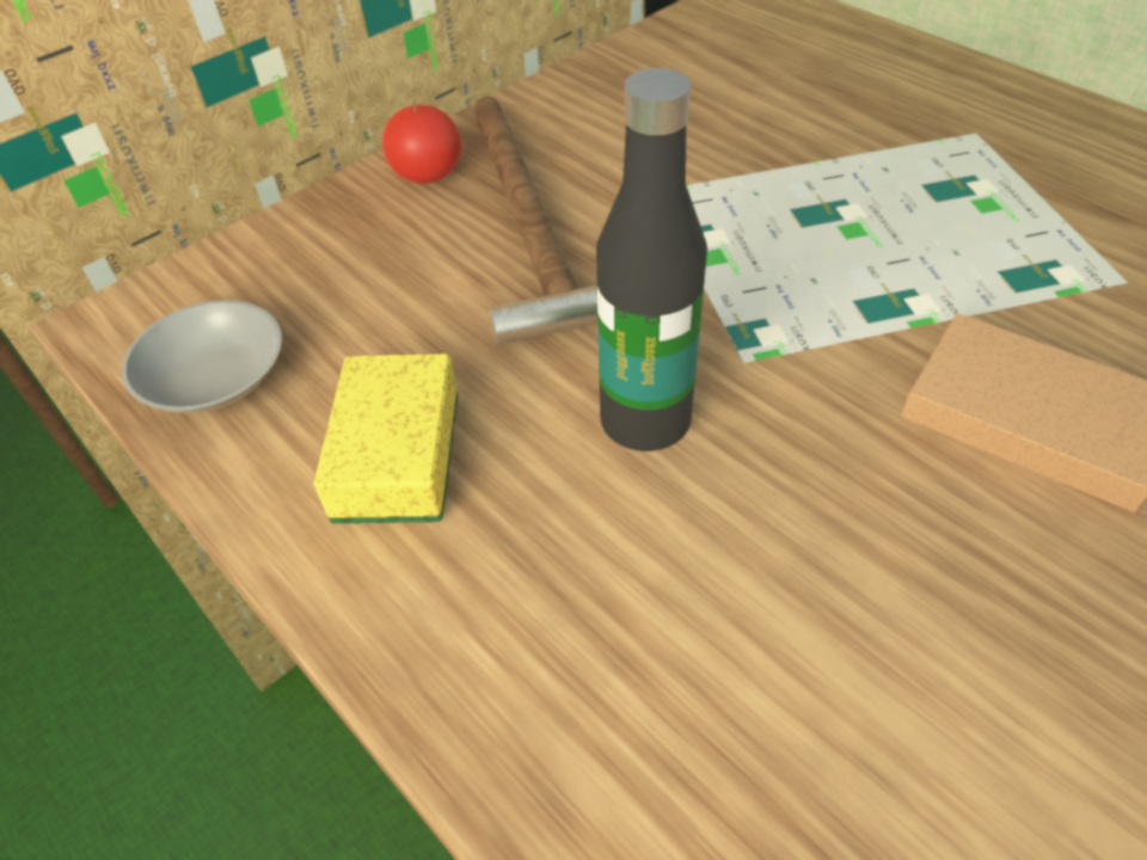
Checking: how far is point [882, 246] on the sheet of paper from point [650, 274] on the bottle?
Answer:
~31.1 cm.
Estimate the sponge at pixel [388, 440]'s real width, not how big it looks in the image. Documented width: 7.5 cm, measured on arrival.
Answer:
7.5 cm.
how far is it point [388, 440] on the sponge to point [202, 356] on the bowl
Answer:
~19.8 cm.
